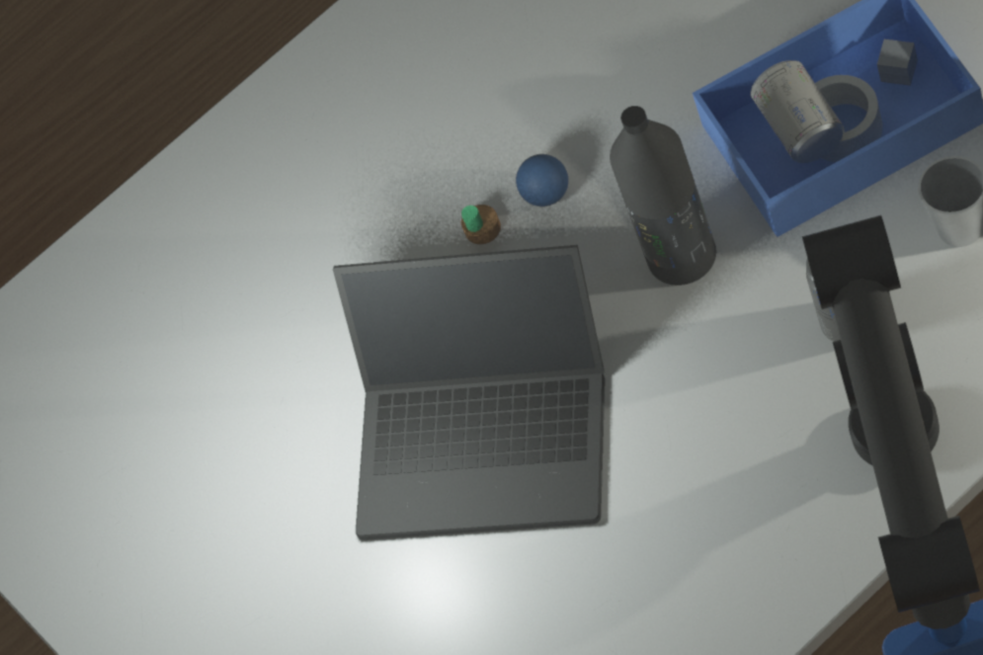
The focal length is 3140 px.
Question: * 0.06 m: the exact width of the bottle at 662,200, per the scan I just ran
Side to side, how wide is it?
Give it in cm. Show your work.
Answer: Real span ≈ 6.0 cm (from the question)
There's nothing to calculate: the width is 6.0 cm.
